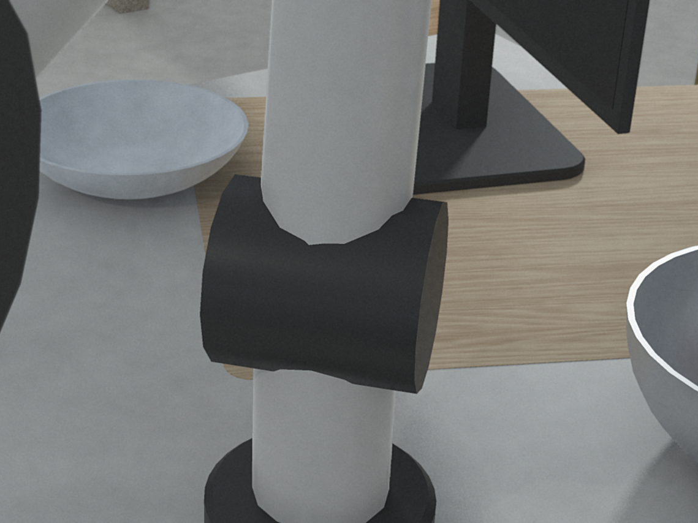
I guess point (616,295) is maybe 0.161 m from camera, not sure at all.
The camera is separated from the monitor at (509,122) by 1.097 m.
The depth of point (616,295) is 0.891 m.
